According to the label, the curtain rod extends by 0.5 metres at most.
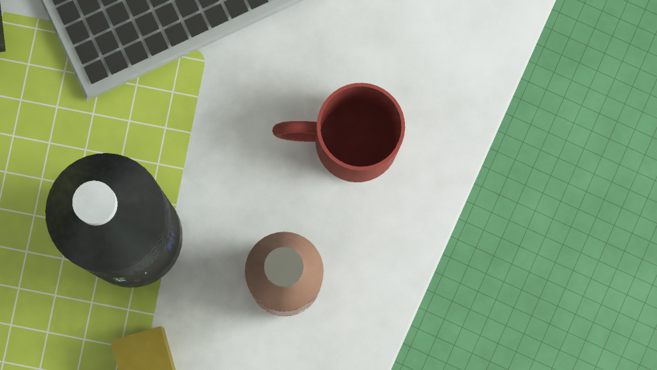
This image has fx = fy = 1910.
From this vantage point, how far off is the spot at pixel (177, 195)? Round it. It's 1.6 metres away.
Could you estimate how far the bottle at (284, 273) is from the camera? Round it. Estimated at 1.5 metres.
